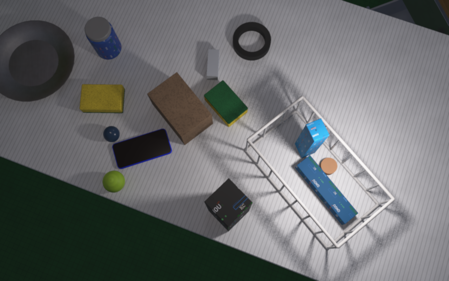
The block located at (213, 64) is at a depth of 125.2 cm.
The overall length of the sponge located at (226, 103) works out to 11 cm.
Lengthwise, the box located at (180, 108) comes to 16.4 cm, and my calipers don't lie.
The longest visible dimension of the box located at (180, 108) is 16.4 cm.
